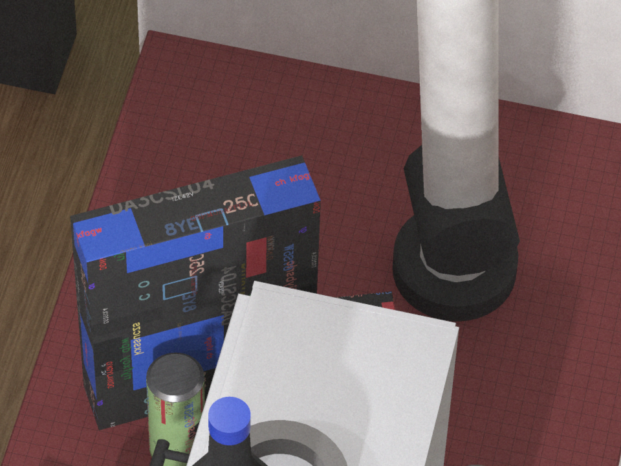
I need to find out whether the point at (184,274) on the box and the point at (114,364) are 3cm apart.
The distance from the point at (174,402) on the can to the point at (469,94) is 39cm.
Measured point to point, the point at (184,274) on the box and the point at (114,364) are 14cm apart.
